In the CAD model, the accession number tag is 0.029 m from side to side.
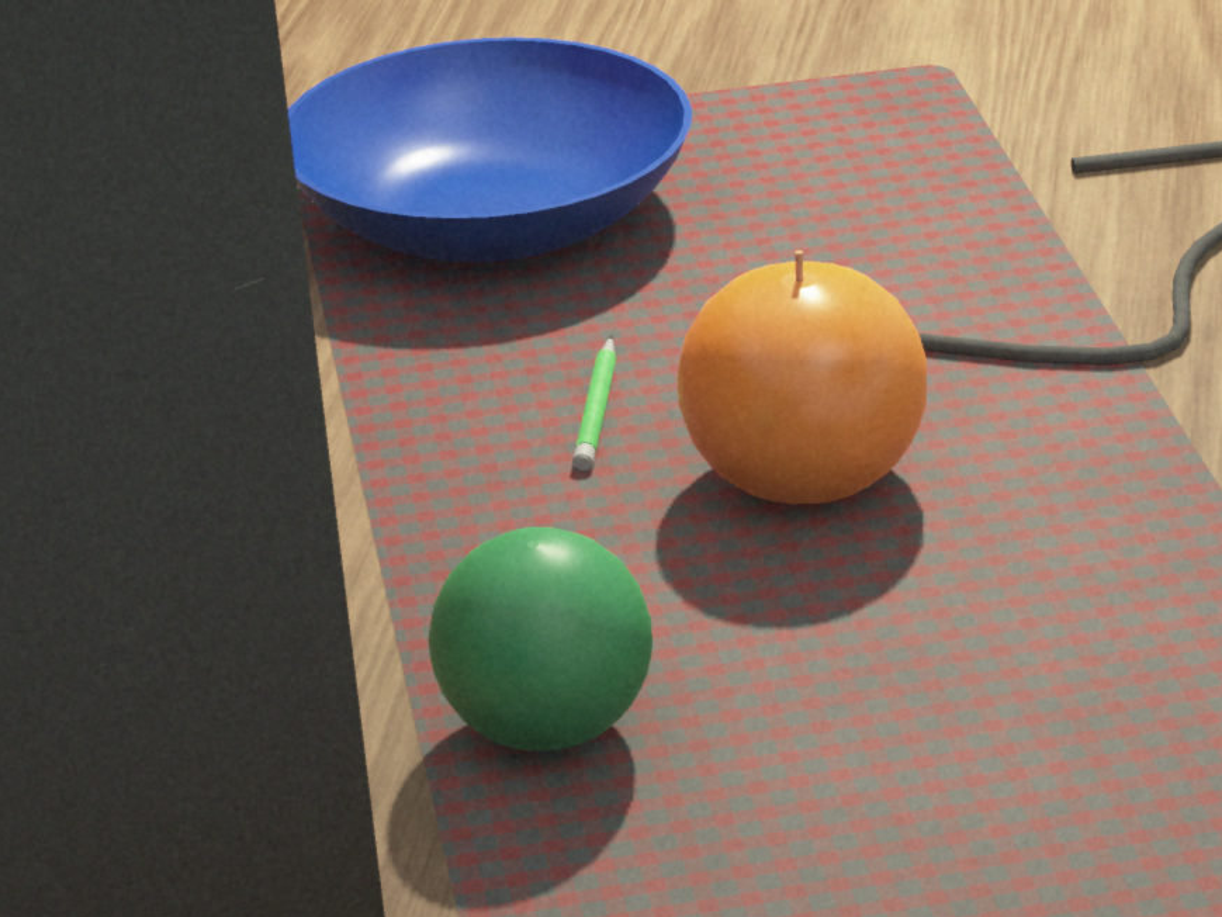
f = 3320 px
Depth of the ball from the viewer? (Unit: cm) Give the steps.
Physical span: about 6.5 cm
Opposite edges: (429, 639), (651, 639)
Span in the image = 651 - 429 = 222 px
Depth = focal length * physical span / span in the image = 3320 * 6.5 / 222 = 97.2 cm
